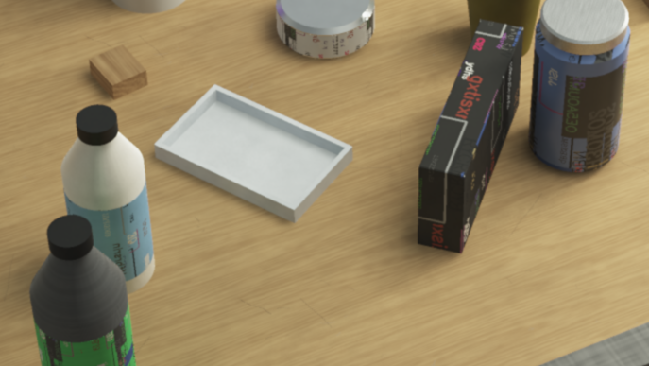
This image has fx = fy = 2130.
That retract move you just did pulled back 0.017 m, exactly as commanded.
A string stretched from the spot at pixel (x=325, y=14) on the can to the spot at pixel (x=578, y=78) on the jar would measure 0.3 m.
